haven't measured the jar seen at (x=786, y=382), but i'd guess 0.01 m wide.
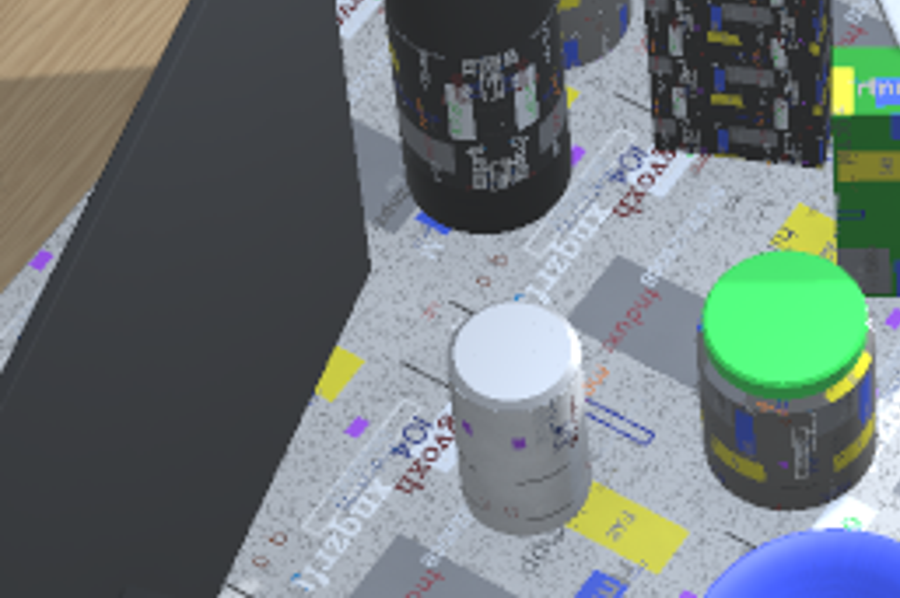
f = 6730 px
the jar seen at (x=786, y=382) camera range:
3.31 m.
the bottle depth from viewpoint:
3.36 m.
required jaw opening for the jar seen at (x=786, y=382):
0.08 m.
